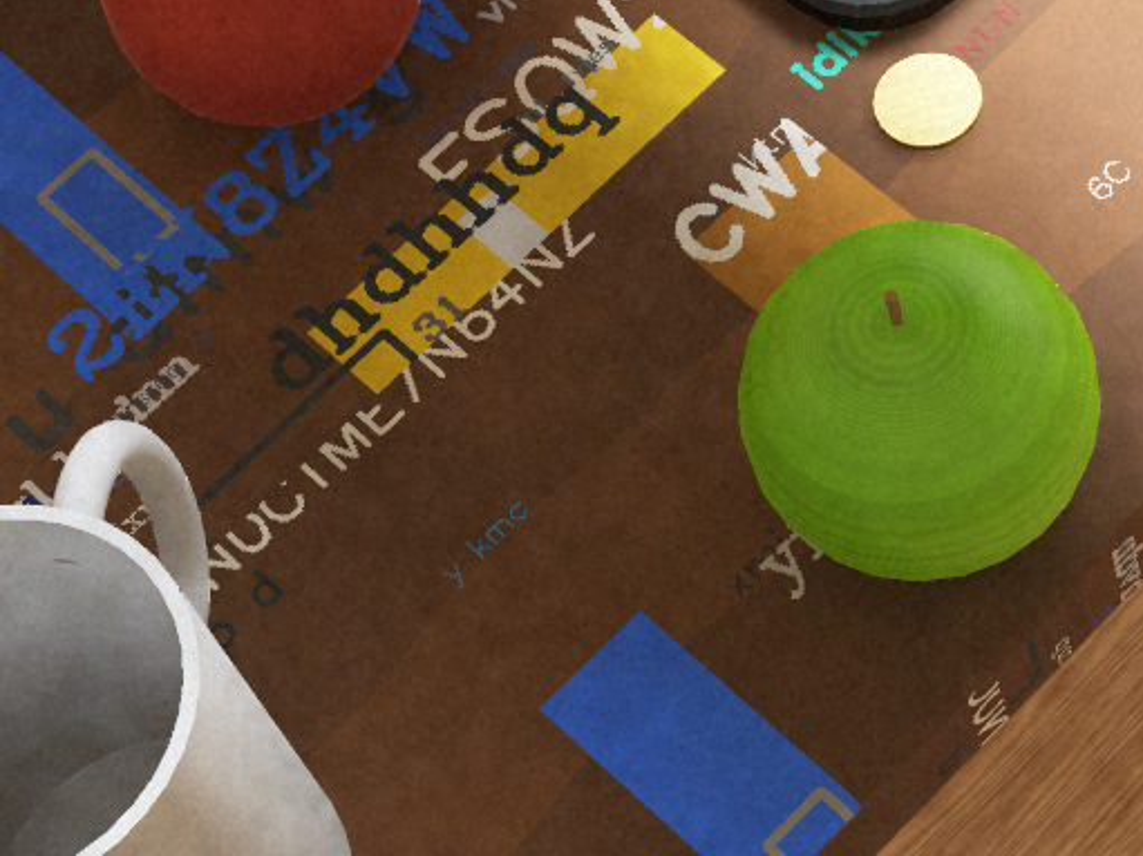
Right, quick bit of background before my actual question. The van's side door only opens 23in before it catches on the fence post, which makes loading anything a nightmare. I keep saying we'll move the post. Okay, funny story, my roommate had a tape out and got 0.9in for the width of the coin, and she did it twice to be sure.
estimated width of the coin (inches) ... 0.9
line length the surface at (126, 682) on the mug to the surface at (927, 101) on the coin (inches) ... 8.1
